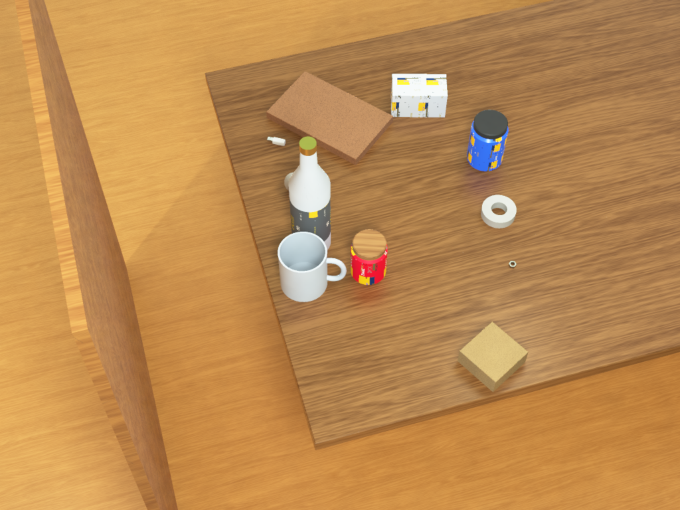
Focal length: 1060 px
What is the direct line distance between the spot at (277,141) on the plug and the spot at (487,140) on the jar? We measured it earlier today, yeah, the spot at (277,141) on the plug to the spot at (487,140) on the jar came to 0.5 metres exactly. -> 0.5 metres.
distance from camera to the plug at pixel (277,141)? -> 2.52 metres.
